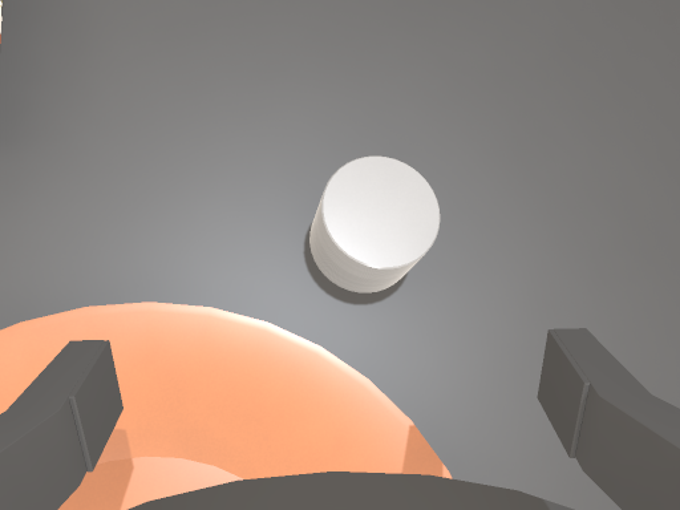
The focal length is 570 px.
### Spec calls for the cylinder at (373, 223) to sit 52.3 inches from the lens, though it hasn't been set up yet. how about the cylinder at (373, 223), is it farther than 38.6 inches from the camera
No

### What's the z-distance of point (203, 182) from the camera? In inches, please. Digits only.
8.3

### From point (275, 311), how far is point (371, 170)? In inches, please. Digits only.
2.3

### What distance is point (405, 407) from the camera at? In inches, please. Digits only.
7.8

